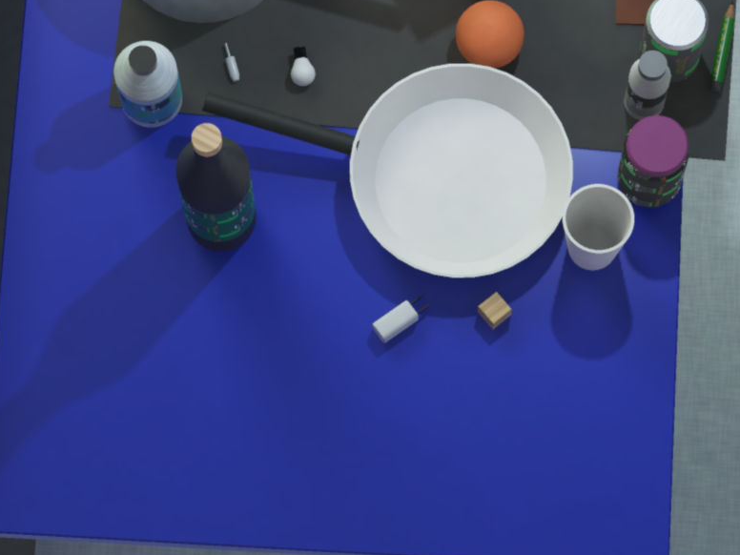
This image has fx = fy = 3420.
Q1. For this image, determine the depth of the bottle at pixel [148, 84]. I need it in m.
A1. 3.63 metres from the camera.

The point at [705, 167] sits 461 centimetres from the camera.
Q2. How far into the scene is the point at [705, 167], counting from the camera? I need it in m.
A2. Depth: 4.61 metres.

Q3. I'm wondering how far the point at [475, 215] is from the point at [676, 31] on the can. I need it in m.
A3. It comes to 0.3 metres.

